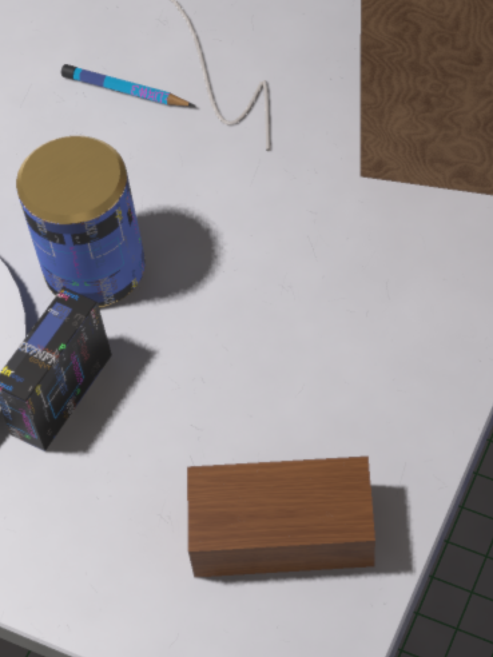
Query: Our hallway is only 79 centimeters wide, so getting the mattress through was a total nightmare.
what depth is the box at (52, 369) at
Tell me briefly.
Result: Close to 100.2 centimeters.
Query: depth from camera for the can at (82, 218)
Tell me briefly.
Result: About 101.3 centimeters from the camera.
